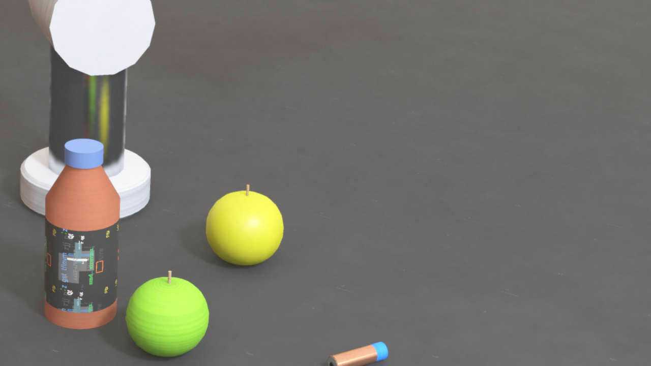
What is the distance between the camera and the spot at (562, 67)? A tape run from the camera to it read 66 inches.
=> 66 inches
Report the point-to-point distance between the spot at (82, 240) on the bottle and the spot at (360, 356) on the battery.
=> about 8.7 inches
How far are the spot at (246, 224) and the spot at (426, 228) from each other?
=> about 8.2 inches
